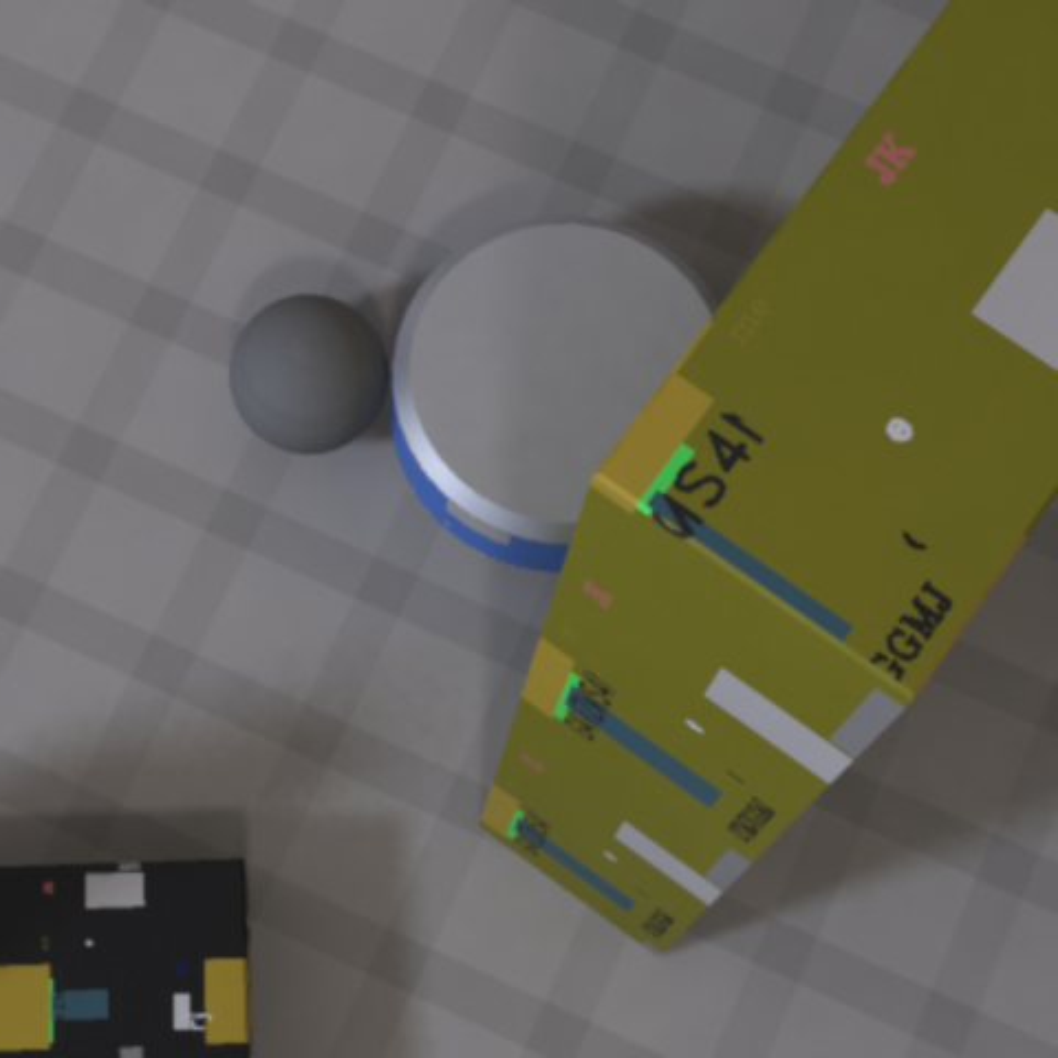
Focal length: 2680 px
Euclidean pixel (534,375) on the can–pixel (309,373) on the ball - 5.5 centimeters
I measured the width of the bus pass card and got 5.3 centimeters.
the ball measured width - 3.8 centimeters
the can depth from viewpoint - 65 centimeters
